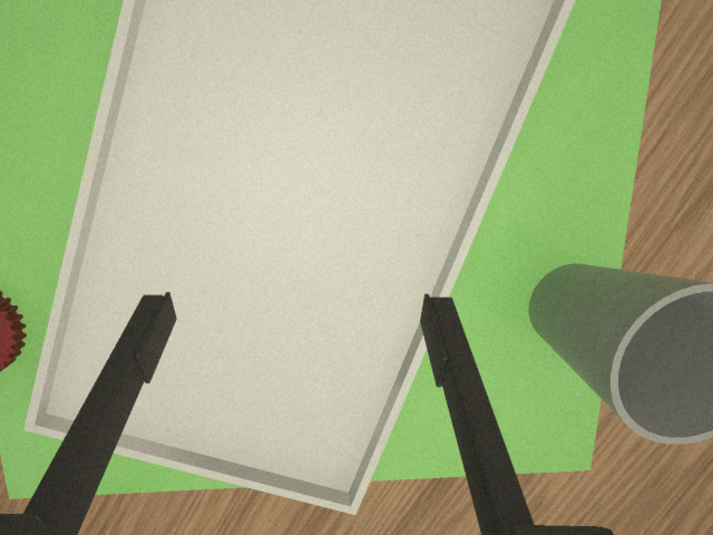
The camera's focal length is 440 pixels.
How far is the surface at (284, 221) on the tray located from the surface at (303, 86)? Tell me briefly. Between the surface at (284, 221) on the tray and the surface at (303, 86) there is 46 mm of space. I get 46 mm.
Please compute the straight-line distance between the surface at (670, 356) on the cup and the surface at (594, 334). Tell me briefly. Straight line: 43 mm.
